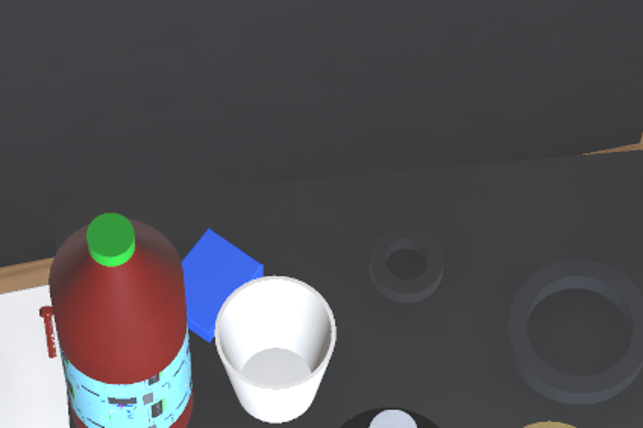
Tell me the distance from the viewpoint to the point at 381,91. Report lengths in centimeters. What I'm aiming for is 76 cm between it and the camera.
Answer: About 299 cm.
